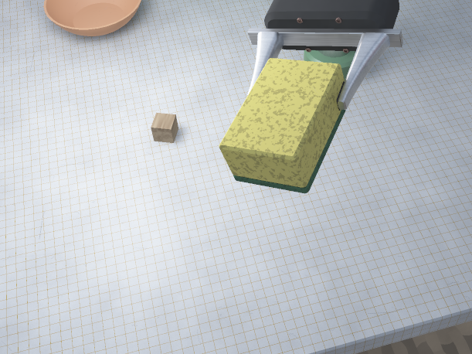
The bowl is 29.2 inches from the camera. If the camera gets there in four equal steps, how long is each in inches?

7.3 inches.

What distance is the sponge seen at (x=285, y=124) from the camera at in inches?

13.7 inches.

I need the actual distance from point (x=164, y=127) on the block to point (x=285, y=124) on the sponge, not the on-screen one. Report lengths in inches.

10.6 inches.

